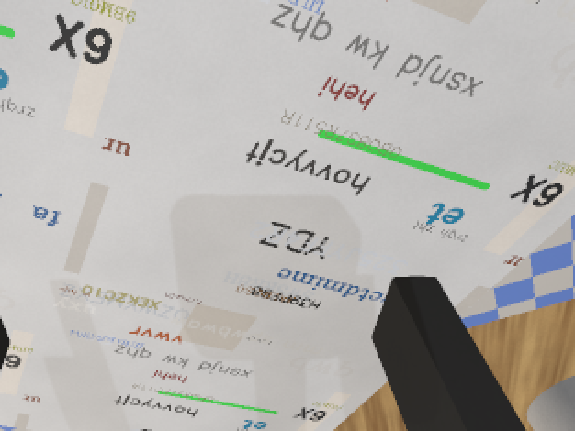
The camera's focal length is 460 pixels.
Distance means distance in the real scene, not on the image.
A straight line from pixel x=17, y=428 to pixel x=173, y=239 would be 5.1 inches long.
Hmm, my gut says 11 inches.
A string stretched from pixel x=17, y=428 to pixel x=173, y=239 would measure 5.1 inches.
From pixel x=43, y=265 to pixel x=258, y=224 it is 2.6 inches.
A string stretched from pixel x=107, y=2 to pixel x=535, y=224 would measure 5.3 inches.
